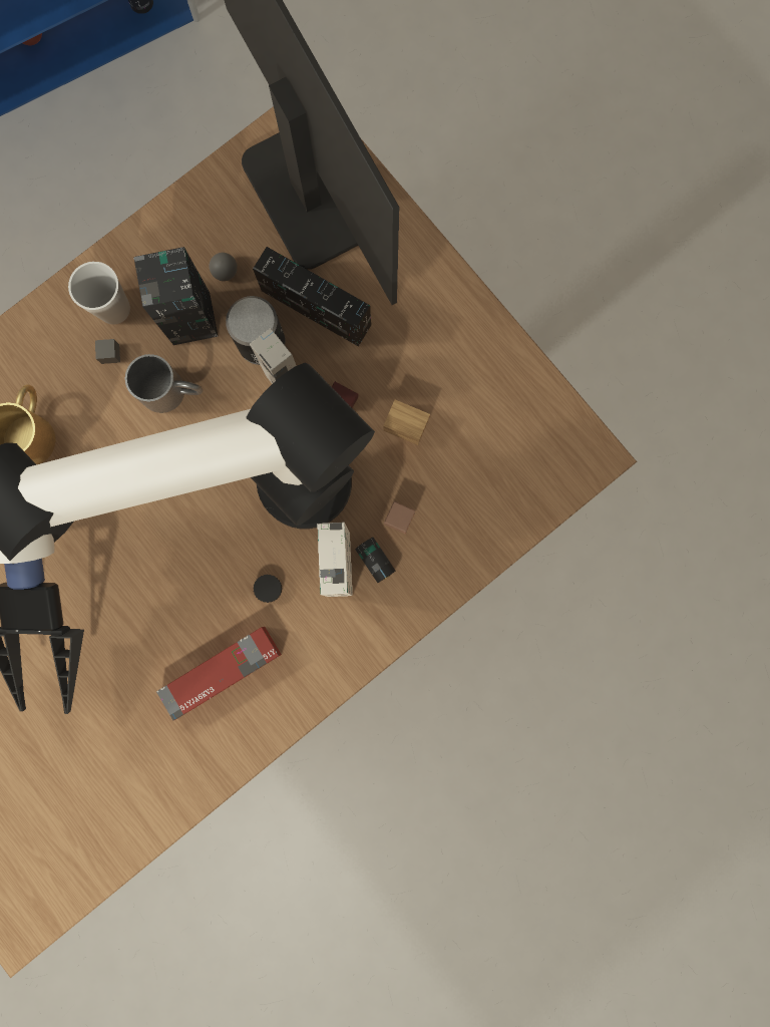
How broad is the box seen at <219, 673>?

0.05 m

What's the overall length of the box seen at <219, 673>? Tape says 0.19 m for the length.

0.19 m

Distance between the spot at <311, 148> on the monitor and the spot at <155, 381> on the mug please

0.44 m

